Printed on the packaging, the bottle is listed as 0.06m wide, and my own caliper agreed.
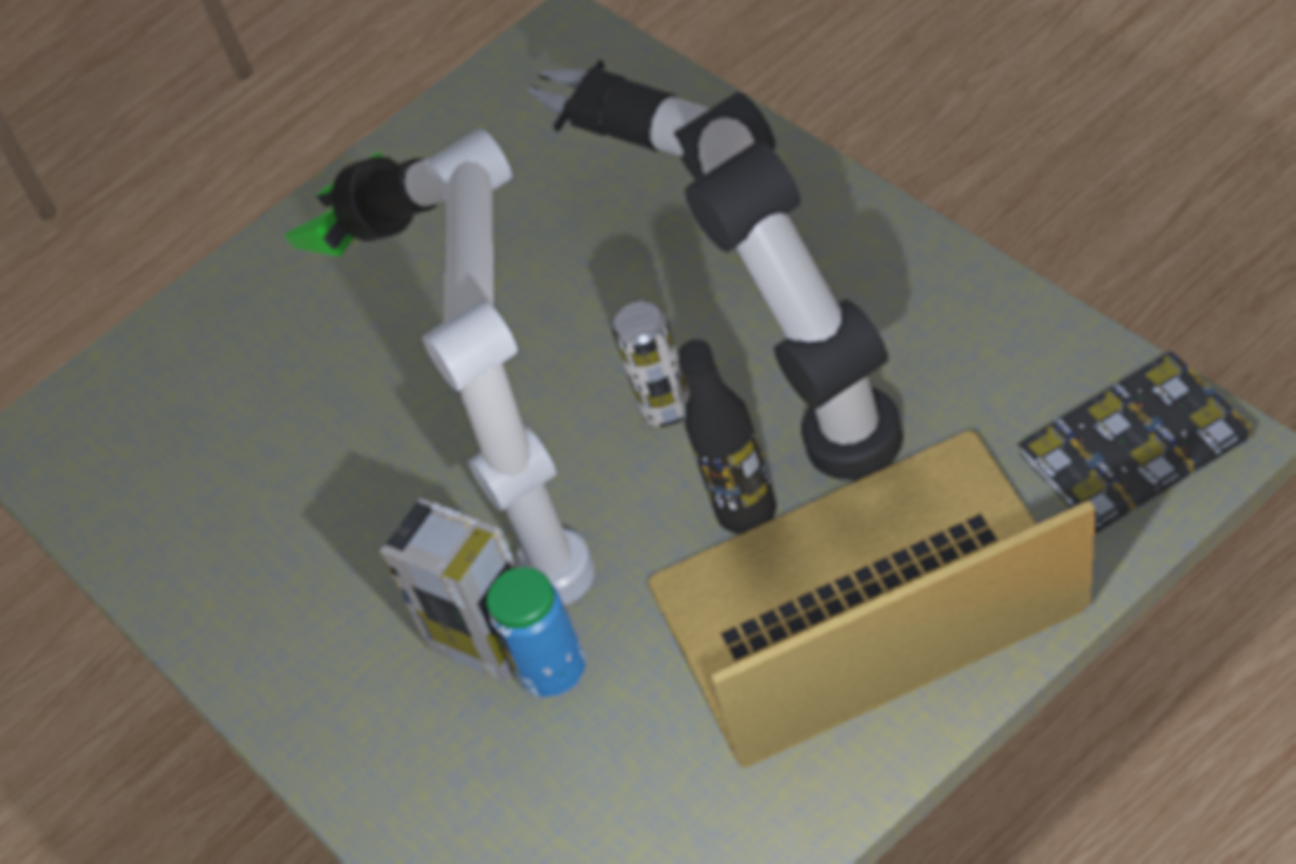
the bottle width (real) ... 0.06m
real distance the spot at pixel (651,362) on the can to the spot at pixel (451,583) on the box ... 0.33m
